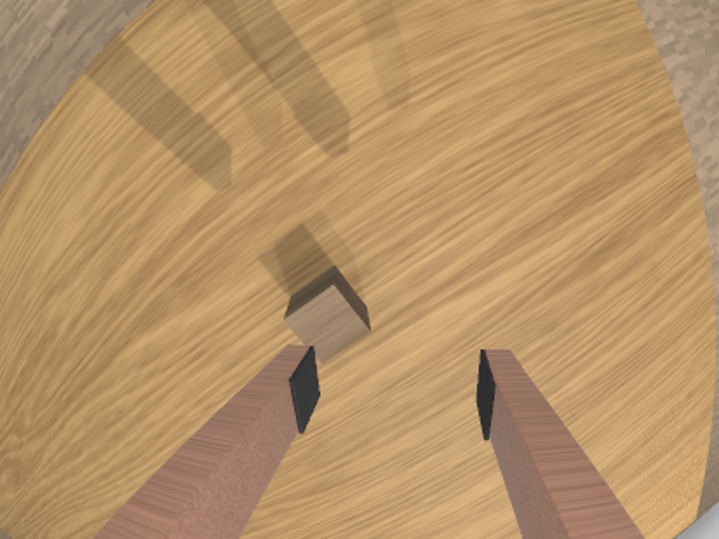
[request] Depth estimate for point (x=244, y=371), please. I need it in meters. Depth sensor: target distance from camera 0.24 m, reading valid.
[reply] 0.24
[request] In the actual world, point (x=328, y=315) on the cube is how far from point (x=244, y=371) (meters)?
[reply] 0.091
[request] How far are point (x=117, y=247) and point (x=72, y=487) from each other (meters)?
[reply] 0.318
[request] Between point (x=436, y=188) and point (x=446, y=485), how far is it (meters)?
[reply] 0.262
